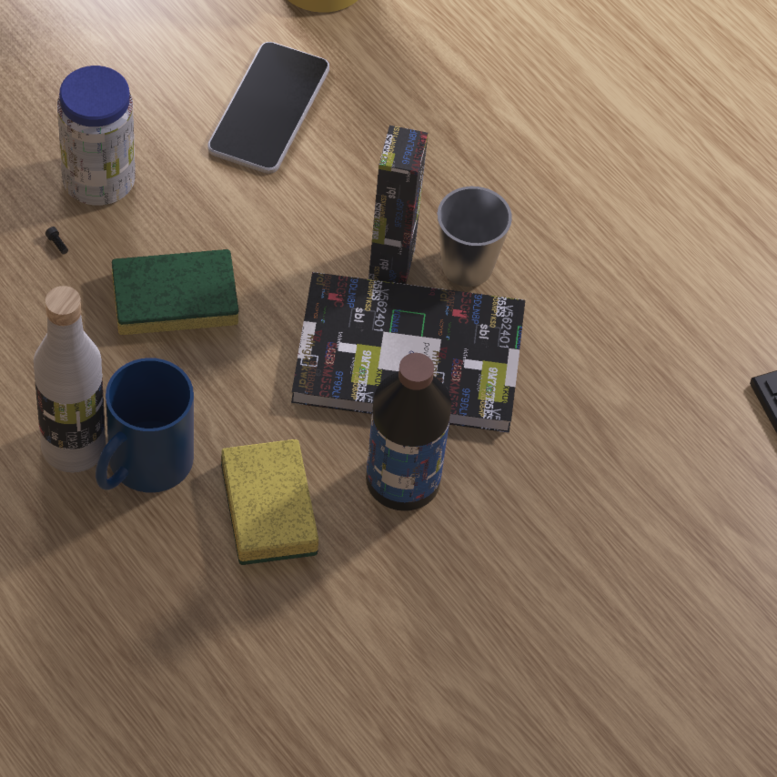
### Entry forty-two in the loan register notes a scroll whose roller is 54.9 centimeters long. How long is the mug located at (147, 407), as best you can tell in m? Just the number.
0.13

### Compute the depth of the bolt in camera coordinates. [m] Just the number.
2.6

